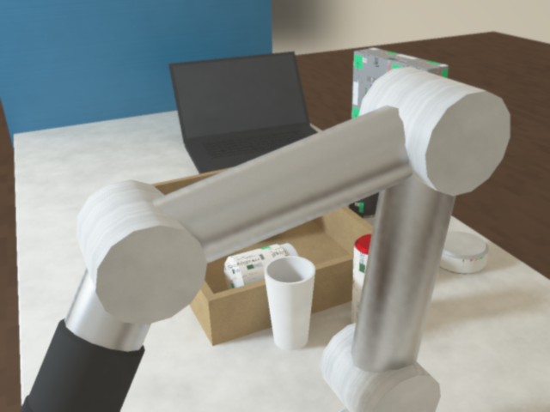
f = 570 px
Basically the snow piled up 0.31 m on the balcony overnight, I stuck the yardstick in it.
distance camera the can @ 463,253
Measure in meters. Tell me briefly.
0.901 m, roughly.
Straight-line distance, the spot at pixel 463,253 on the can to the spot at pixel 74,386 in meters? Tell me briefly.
Around 0.666 m.
